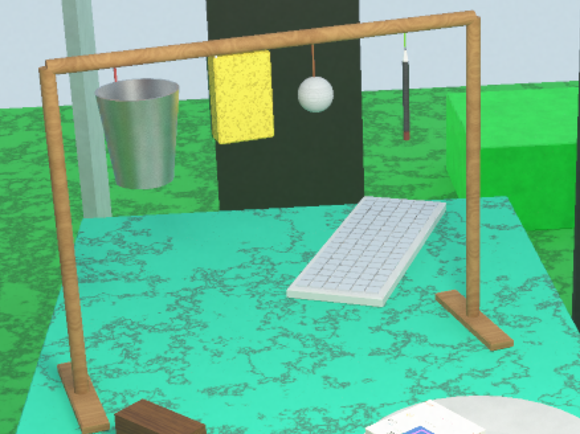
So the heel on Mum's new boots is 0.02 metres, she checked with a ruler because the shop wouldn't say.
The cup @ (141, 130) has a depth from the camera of 1.38 metres.
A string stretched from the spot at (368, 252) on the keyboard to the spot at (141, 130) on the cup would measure 0.57 metres.
